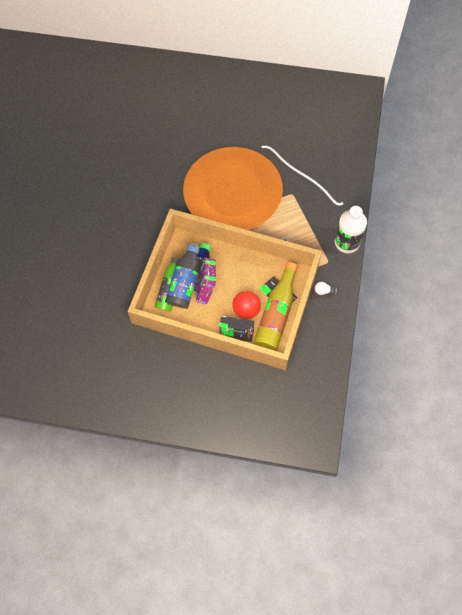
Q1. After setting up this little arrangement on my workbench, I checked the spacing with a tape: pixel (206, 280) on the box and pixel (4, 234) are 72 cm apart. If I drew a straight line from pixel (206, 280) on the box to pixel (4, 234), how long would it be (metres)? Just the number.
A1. 0.72

